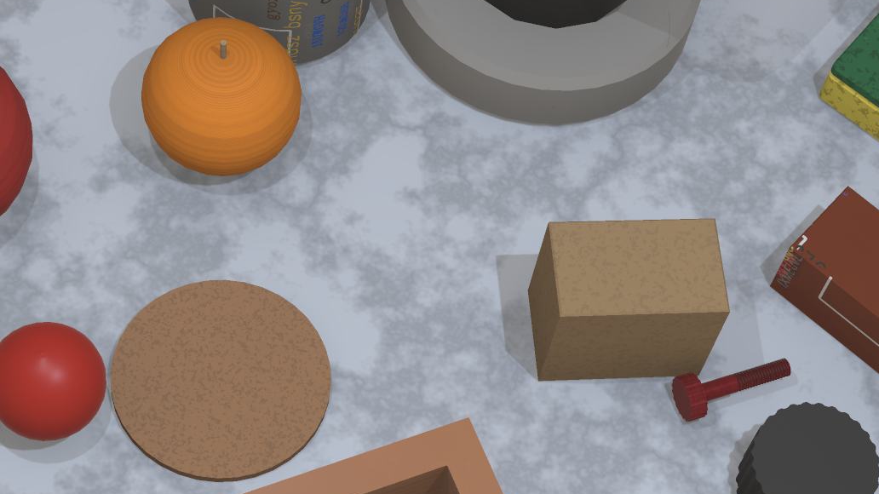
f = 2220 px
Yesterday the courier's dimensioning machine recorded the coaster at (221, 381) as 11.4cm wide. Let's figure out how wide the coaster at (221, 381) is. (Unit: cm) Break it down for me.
True span = 11.4 cm (from the question)
There's nothing to calculate: the width is 11.4 cm.
